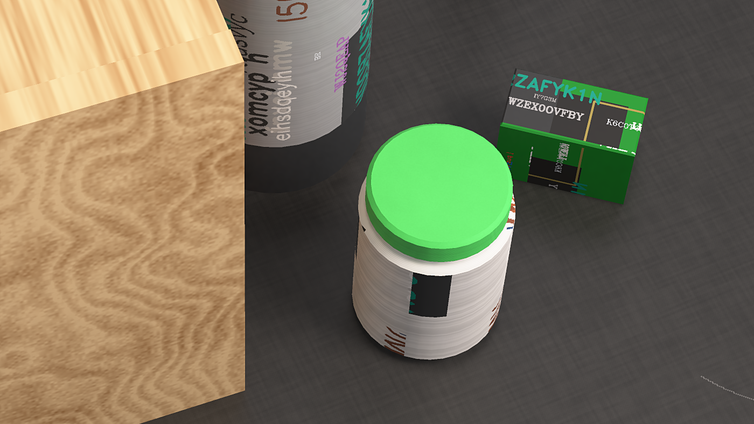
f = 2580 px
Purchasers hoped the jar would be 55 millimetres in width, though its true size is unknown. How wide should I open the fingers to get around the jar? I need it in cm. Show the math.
Depth: about 110.3 cm
Endpoints: (356, 236), (509, 246)
Apparent size = sqrt((509 - 356)^2 + (246 - 236)^2) = 153 px
Actual size = depth * apparent size / focal length = 110.3 * 153 / 2580 = 6.5 cm
